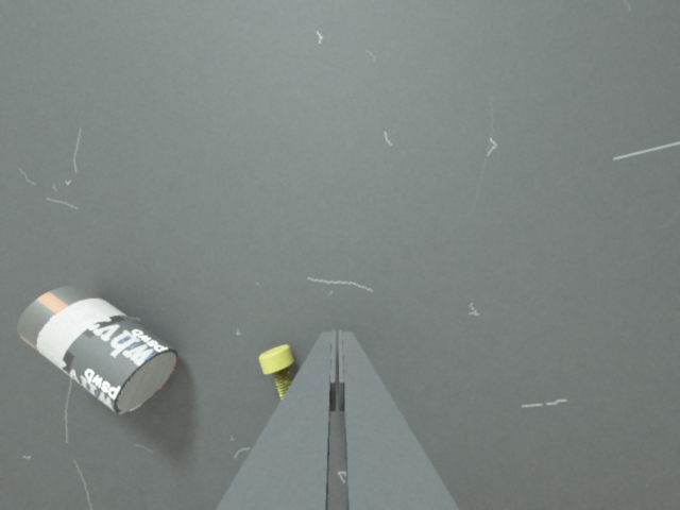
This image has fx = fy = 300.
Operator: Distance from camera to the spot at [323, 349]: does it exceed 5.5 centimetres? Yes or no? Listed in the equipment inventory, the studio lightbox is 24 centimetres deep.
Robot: Yes.
